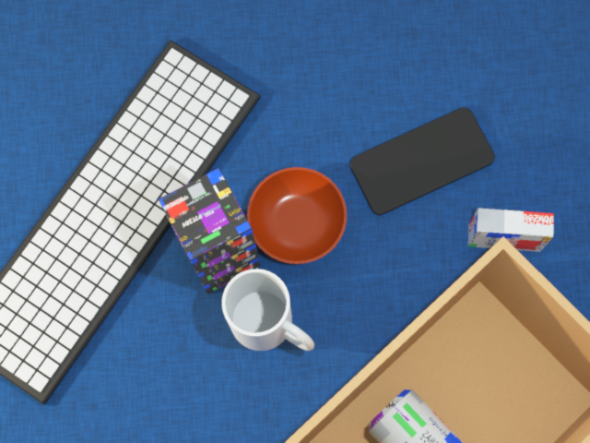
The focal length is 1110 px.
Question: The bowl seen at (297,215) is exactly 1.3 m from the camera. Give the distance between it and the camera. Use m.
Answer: 1.3 metres.

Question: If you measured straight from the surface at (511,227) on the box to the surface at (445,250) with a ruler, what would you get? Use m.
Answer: ~0.1 metres.

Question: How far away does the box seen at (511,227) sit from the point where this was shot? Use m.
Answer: ~1.22 metres.

